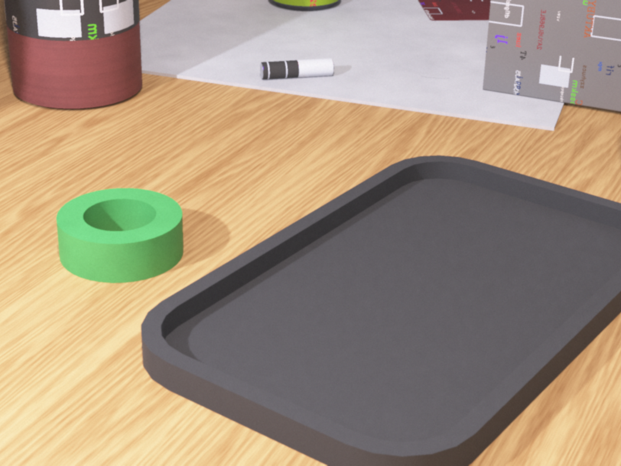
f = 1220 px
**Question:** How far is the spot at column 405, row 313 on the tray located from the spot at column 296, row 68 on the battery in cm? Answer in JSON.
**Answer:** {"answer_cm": 27.7}

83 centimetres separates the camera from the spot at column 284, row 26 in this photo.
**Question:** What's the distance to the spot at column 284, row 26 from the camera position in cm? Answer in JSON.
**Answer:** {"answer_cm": 83}

